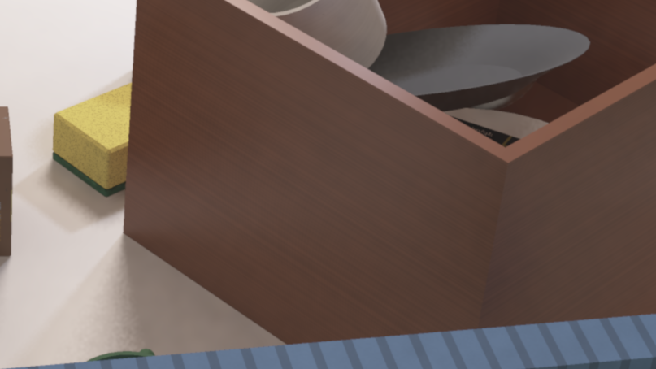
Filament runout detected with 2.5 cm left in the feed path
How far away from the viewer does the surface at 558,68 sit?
159.3 cm

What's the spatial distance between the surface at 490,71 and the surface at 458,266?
22.3 cm

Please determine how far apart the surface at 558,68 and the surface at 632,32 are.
8.4 cm

